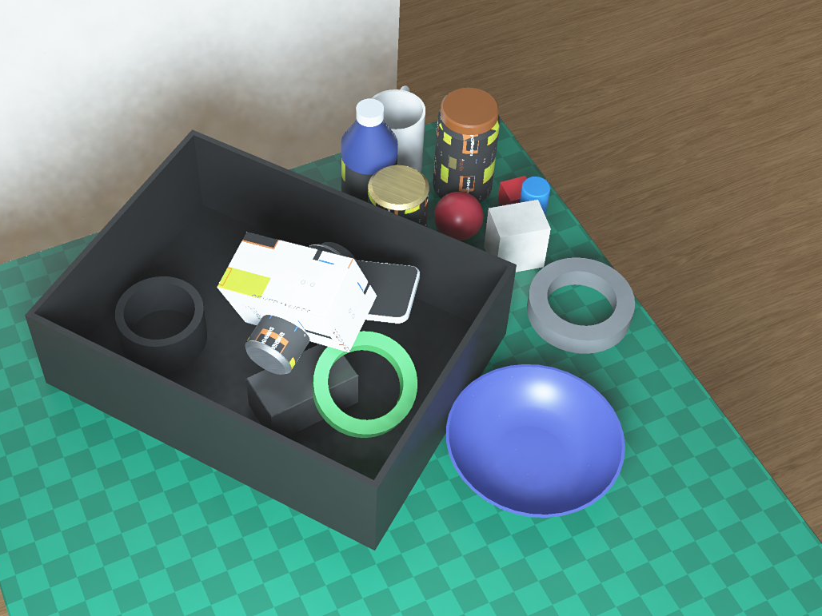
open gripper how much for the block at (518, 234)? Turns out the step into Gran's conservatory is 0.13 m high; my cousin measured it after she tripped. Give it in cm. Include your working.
Depth ≈ 147.3 cm
Edge pixels: (485, 243), (549, 231)
Apparent size = √((549 − 485)² + (243 − 231)²) = 65 px
Focal length ≈ 1320 px
Real size = depth × apparent size ÷ focal length = 147.3 × 65 ÷ 1320 = 7.3 cm
